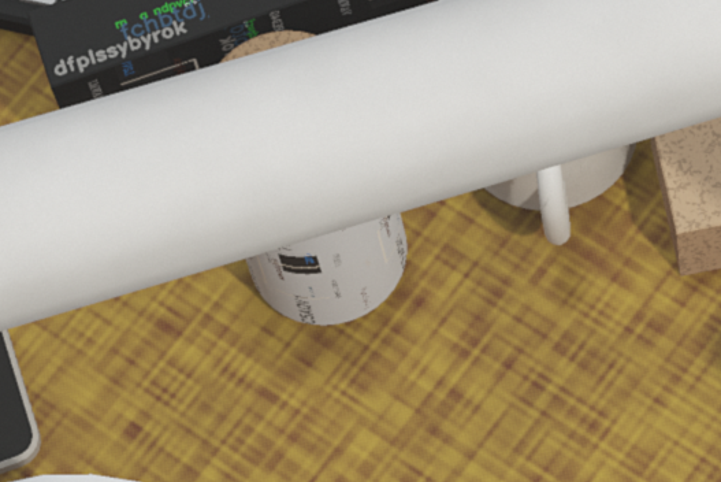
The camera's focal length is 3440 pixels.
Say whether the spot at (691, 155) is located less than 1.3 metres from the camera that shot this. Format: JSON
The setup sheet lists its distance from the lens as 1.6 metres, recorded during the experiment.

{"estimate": false}

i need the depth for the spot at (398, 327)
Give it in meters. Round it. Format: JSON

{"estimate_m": 1.6}

